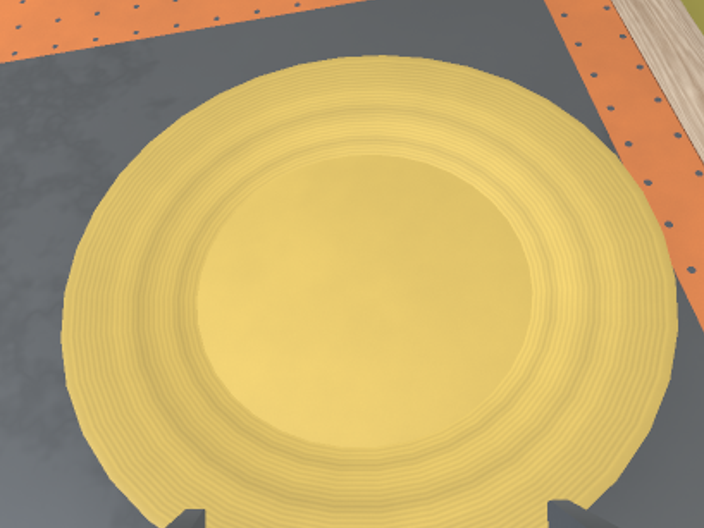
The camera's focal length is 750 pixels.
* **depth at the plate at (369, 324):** 32 centimeters.
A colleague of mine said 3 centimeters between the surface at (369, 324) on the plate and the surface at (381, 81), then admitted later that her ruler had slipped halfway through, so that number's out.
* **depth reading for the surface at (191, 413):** 30 centimeters.
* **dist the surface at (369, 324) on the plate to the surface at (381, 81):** 13 centimeters.
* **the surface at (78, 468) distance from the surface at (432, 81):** 24 centimeters.
